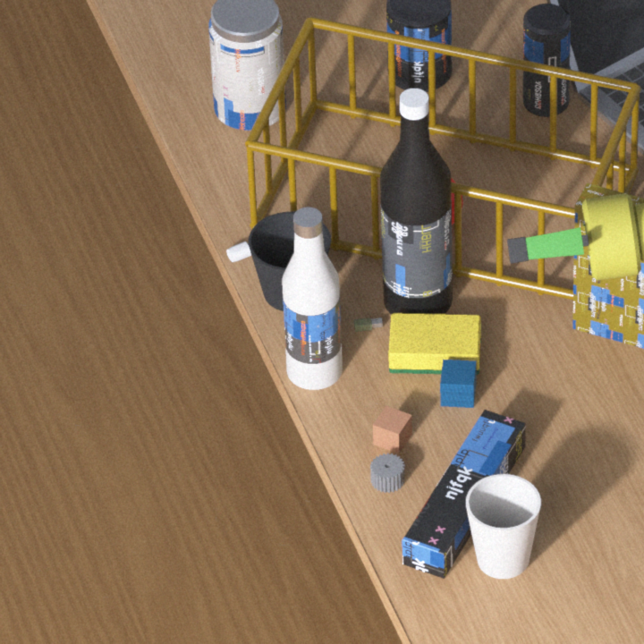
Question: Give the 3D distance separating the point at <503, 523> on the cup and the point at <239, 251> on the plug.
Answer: Approx. 0.5 m

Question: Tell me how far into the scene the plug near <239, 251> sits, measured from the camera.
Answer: Approx. 4.86 m

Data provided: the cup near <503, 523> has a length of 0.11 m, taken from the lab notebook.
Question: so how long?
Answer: 0.11 m

